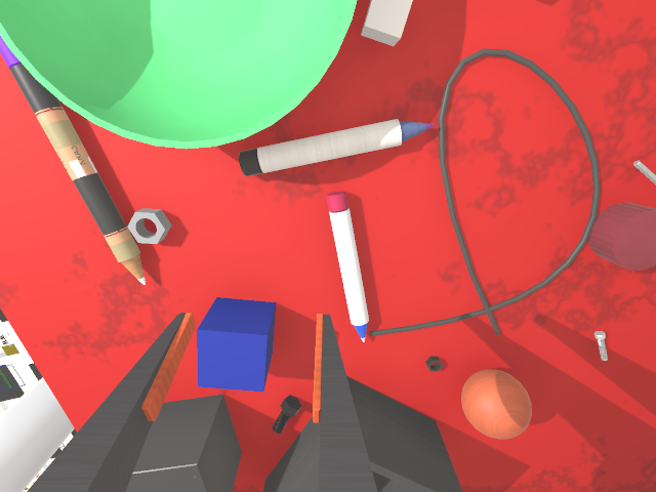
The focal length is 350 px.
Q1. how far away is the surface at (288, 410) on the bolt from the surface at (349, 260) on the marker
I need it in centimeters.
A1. 12.2 centimetres.

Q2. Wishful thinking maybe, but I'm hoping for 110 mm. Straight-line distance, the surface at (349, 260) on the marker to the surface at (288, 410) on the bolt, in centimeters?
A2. 12.2 centimetres.

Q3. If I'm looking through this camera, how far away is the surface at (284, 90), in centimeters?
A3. 17 centimetres.

